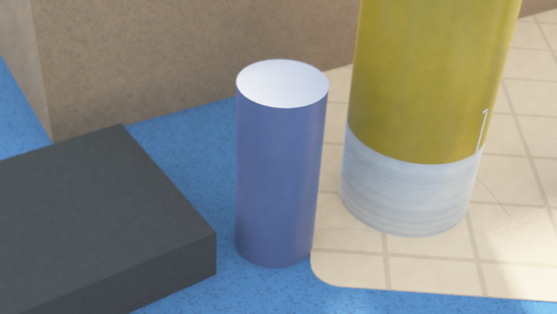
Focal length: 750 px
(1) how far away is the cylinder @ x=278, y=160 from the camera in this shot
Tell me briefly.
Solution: The z-distance from the camera to the cylinder @ x=278, y=160 is 0.271 meters.
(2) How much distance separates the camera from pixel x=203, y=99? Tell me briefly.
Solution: Measured from the camera, pixel x=203, y=99 is 0.398 meters away.
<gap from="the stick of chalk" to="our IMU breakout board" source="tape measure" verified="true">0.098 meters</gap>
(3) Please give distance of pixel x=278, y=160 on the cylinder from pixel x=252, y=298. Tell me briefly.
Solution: The direct distance between pixel x=278, y=160 on the cylinder and pixel x=252, y=298 works out to 0.059 meters.
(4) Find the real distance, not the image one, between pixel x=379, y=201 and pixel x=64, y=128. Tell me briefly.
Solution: The vector from pixel x=379, y=201 to pixel x=64, y=128 has a length of 0.158 meters.
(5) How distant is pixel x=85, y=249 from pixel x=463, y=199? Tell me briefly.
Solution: Straight-line distance, pixel x=463, y=199 to pixel x=85, y=249: 0.159 meters.
